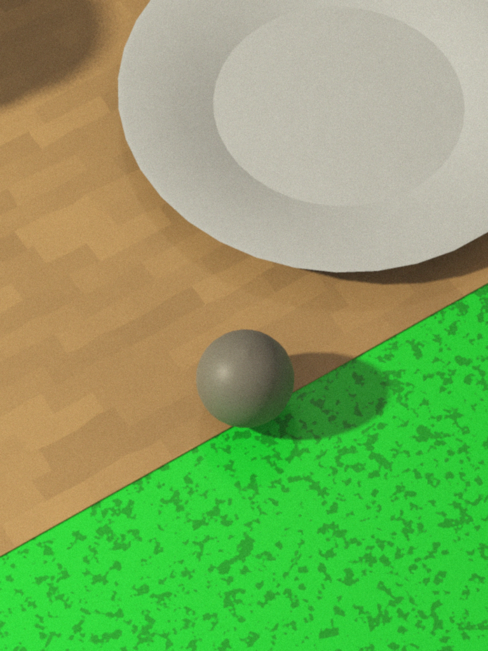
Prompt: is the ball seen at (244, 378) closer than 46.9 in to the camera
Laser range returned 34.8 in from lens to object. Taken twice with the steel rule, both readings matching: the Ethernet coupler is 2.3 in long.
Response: Yes

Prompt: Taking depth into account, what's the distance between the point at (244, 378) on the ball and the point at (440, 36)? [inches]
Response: 9.4 in

